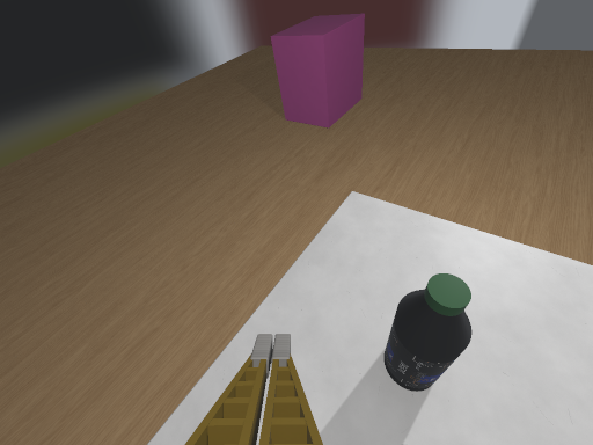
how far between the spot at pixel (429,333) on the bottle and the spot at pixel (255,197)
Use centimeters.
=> Approximately 184.6 centimeters.
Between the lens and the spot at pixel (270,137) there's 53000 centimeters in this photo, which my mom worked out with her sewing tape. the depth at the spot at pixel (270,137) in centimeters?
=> 53000 centimeters can't be right. It looks like about 261.9 centimeters.
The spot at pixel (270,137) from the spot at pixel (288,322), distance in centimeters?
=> Approximately 245.7 centimeters.
